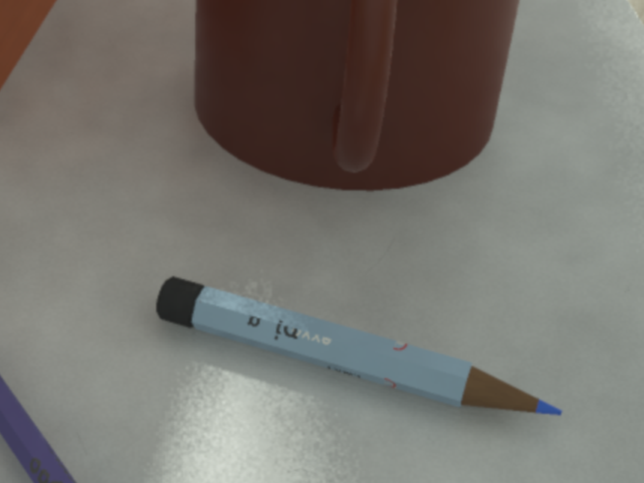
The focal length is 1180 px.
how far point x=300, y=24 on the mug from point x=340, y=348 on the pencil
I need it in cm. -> 8.4 centimeters.
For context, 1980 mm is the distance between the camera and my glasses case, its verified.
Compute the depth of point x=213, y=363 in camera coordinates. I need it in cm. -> 26.4 centimeters.
